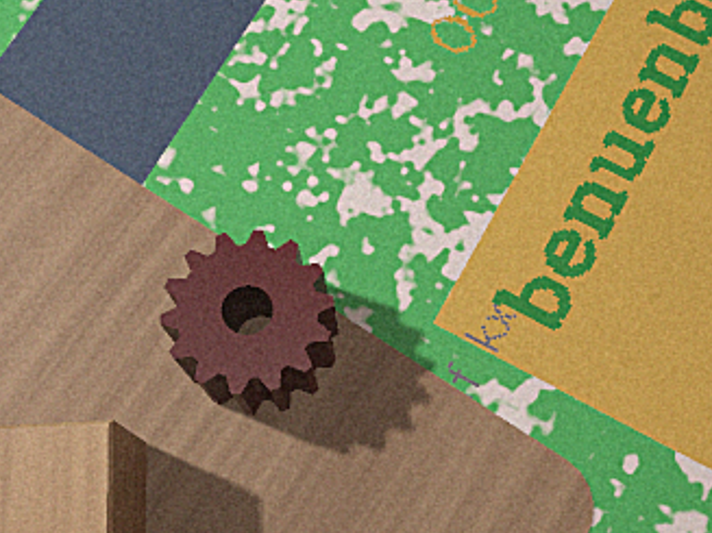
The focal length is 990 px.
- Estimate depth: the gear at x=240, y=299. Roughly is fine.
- 8 inches.
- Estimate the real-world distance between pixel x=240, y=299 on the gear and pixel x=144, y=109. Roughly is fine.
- 2 inches.
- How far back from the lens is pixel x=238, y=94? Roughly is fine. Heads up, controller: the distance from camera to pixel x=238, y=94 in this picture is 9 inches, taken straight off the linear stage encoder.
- 9 inches.
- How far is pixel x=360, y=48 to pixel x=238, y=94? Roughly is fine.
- 1 inch.
